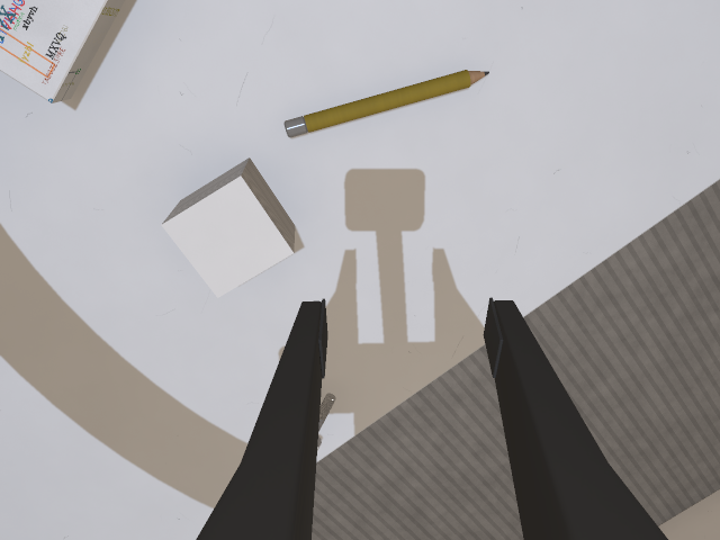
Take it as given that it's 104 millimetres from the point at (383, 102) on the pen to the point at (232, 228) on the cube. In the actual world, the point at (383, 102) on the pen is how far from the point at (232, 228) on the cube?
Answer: 104 millimetres.
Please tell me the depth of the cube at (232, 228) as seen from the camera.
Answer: 282 millimetres.
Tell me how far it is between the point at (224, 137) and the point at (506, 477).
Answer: 1440 millimetres.
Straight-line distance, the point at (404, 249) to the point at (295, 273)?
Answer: 68 millimetres.
